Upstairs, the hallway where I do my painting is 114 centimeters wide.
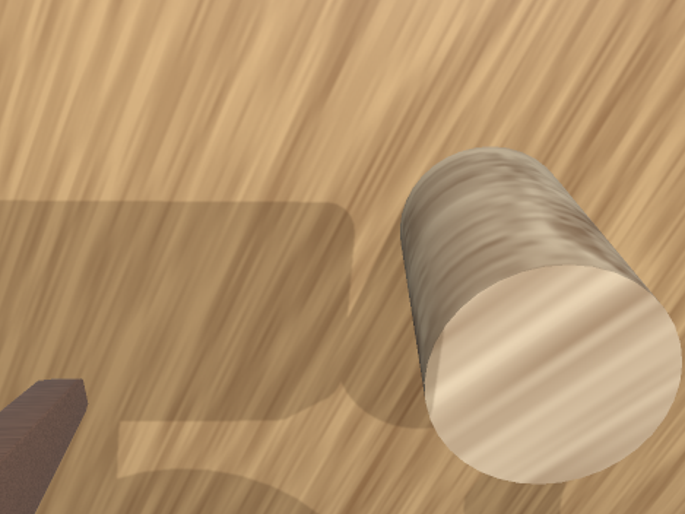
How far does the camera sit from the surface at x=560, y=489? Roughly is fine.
17 centimeters

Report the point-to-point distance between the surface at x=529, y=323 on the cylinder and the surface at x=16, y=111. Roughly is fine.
10 centimeters

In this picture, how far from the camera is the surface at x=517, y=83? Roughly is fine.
13 centimeters

